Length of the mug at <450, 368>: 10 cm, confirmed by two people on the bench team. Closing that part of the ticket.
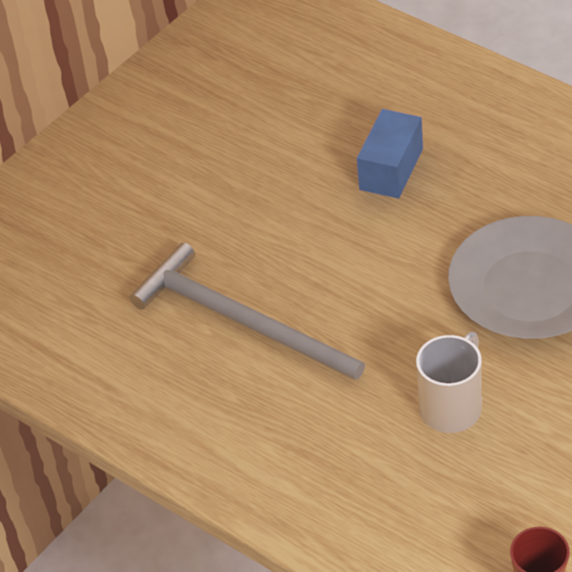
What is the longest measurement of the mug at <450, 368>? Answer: 10 cm.
